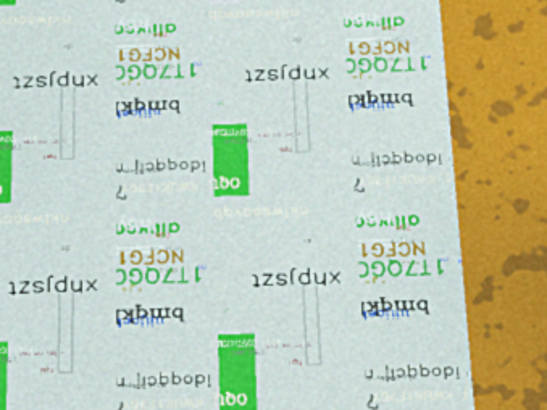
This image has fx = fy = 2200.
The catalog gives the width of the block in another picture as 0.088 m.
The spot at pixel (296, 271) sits 0.502 m from the camera.
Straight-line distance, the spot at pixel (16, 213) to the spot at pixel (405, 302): 0.093 m.
